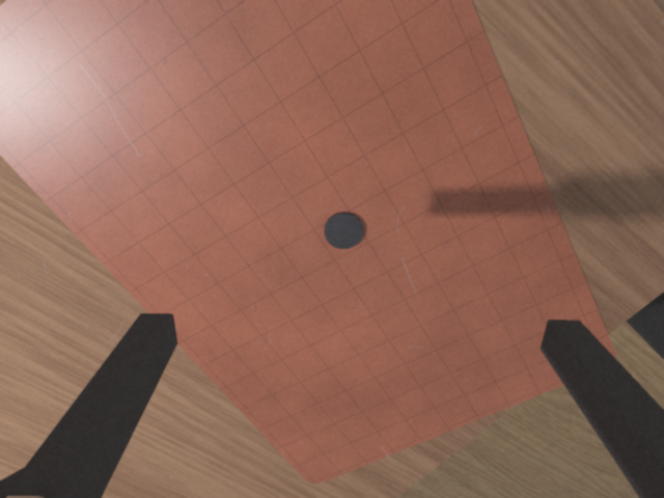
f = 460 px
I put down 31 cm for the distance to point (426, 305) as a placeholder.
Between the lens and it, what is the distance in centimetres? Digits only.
24.2
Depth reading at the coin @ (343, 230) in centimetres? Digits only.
22
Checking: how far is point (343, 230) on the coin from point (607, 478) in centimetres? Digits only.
148.7
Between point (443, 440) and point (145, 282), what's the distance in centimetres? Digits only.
20.3
